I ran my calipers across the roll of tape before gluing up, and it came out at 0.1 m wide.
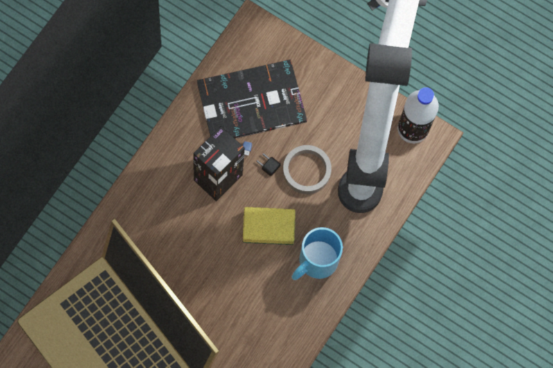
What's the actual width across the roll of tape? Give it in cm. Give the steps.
Physical span = 10.0 cm (as stated)
There's nothing to calculate: the width is 10.0 cm.
